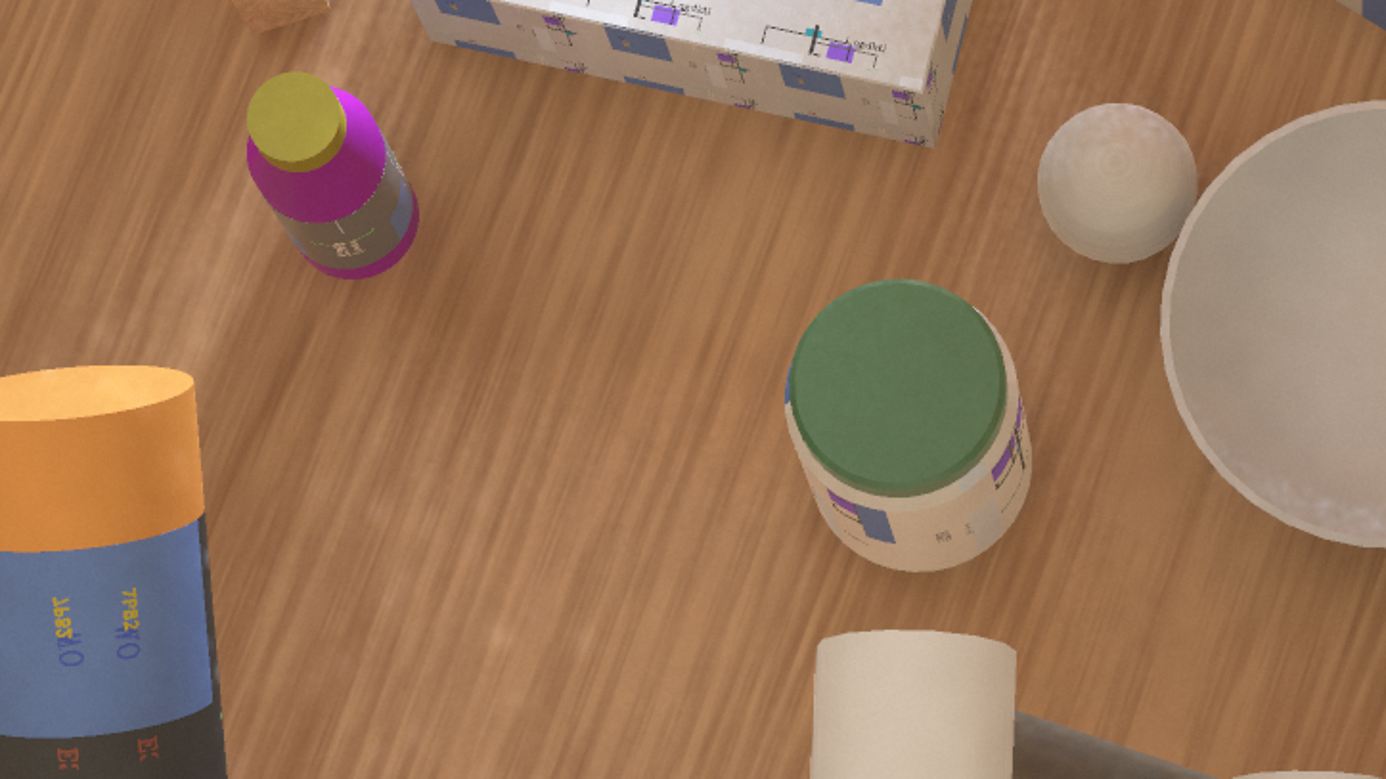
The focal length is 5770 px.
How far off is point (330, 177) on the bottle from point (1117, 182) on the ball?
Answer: 0.26 m
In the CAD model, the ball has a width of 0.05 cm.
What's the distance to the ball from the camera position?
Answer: 1.92 m
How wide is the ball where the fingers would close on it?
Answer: I think there's been a mix-up: it looks like 0.05 m, not 0.05 cm.
